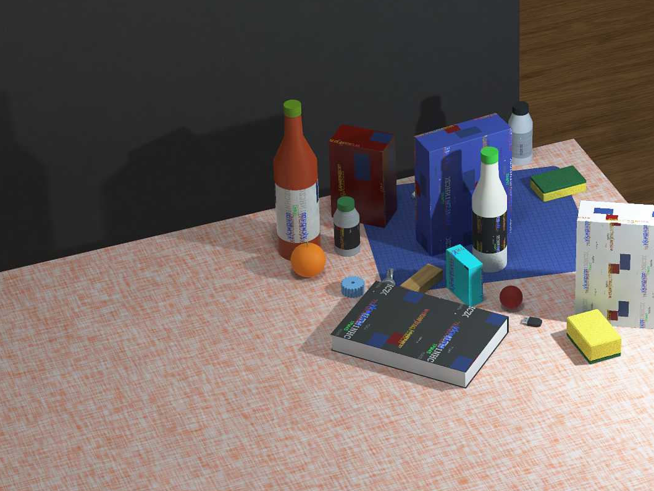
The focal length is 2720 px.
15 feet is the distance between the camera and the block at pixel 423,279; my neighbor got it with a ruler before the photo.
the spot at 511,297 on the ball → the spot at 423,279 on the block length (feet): 0.5
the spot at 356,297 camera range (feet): 15
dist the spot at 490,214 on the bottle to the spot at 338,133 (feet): 1.1
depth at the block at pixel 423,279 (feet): 15
